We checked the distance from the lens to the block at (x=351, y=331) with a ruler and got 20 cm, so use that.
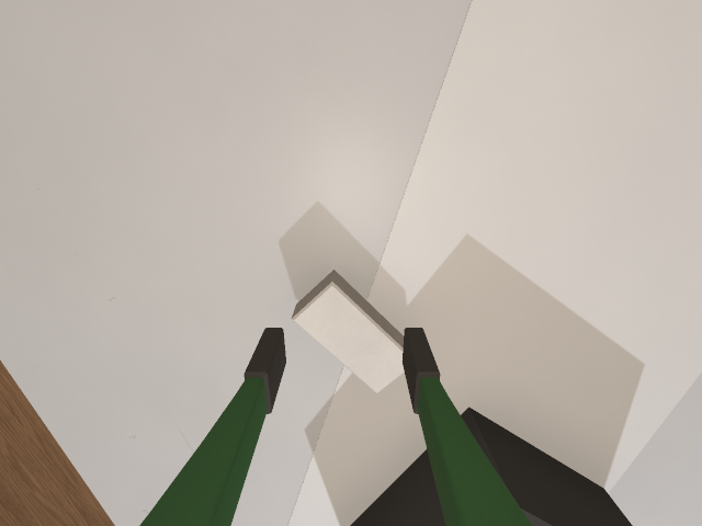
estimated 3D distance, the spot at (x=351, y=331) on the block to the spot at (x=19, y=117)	23 cm
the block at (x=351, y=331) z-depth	20 cm
